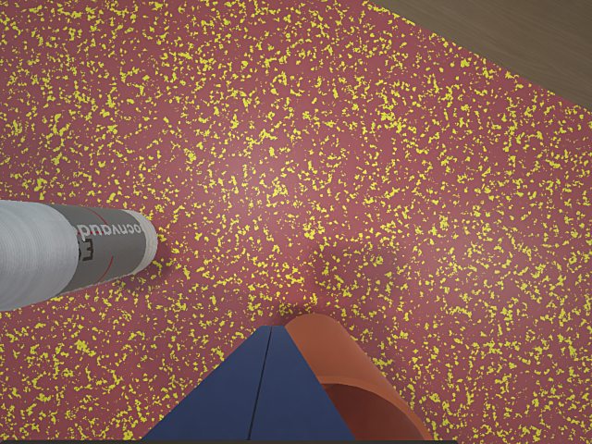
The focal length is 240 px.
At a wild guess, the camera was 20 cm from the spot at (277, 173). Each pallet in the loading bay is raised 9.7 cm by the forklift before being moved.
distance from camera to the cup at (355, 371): 10.1 cm
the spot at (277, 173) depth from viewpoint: 19.9 cm
